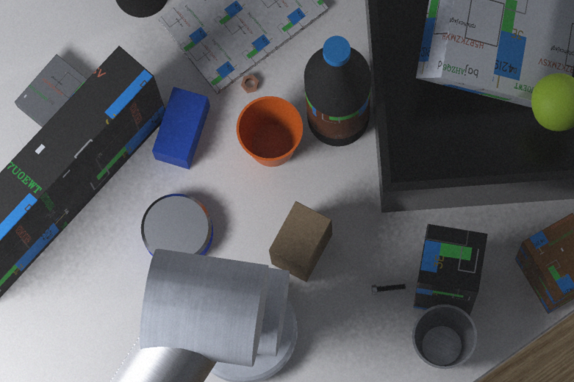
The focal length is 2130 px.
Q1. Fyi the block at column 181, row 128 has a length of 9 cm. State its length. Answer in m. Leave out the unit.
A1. 0.09

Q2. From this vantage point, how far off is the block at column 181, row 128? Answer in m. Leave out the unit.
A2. 2.58

